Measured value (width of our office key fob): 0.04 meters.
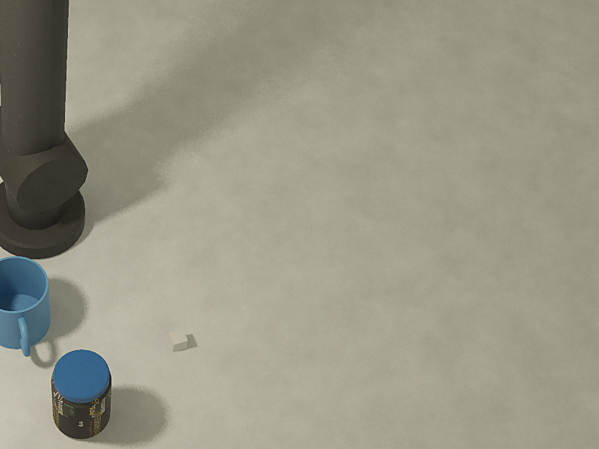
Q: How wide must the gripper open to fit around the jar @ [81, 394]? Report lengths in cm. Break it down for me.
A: Depth ≈ 141.2 cm
Opposite edges: (51, 394), (110, 394)
Size in pixels = 110 - 51 = 59 px
Focal length ≈ 1120 px
Actual size = depth · size in pixels / focal length = 141.2 · 59 / 1120 = 7.4 cm
